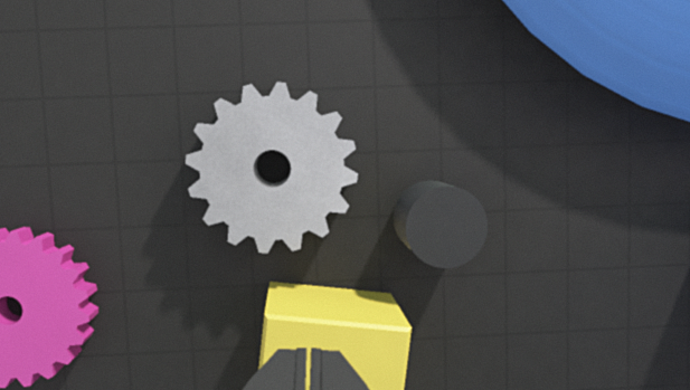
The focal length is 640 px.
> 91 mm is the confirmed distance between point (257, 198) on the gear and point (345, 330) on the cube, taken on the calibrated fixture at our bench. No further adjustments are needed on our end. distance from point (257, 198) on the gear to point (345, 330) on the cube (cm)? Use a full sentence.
Point (257, 198) on the gear and point (345, 330) on the cube are 9.1 centimetres apart.
